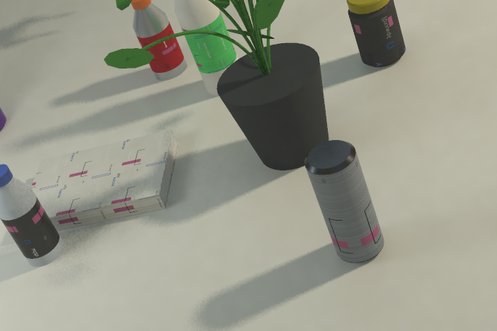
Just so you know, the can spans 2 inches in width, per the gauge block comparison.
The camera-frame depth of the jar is 46.7 inches.
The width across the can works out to 2 inches.
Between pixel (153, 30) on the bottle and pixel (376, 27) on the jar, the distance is 13.5 inches.
